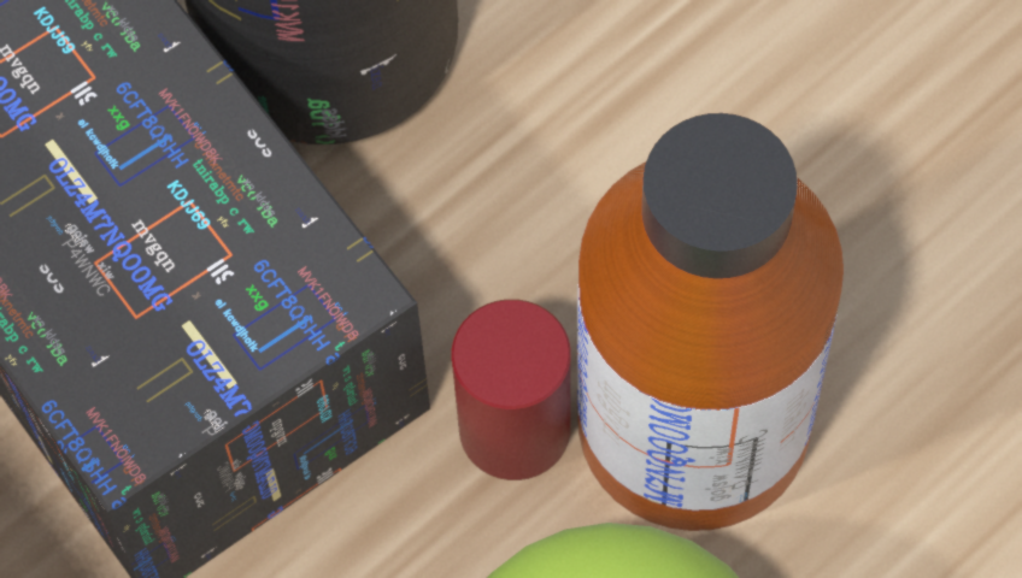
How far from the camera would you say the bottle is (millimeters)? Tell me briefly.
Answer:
Roughly 563 mm.
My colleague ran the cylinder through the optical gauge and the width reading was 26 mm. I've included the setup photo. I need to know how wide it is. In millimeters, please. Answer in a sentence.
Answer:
It's 26 mm.
